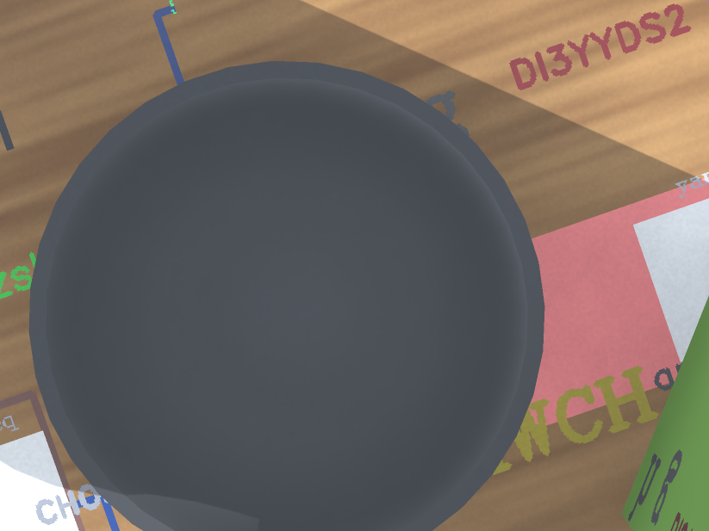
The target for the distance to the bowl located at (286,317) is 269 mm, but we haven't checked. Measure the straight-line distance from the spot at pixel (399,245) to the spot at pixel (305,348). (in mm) 27mm
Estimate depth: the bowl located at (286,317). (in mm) 372mm
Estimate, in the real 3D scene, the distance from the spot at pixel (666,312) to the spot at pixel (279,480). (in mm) 81mm
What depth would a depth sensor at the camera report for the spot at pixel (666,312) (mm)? 374mm
